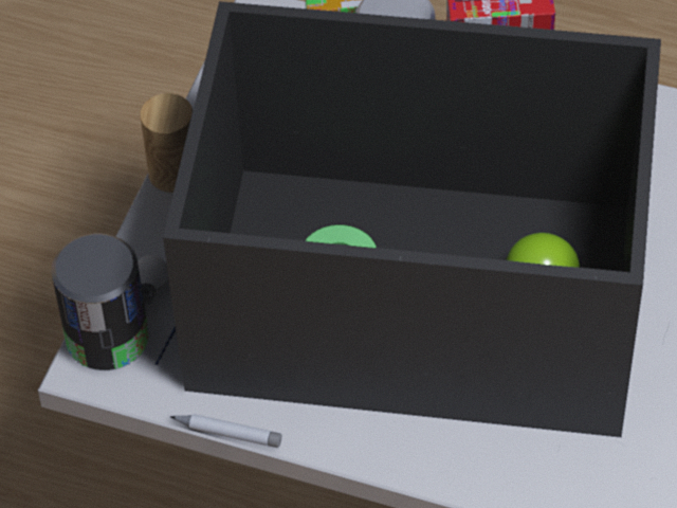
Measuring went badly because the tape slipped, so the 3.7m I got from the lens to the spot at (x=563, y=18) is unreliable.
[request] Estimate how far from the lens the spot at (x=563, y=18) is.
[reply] Approximately 3.12m.
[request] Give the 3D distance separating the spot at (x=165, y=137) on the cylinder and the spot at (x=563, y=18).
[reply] roughly 1.22m
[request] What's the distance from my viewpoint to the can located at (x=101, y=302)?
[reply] It's about 1.88m away.
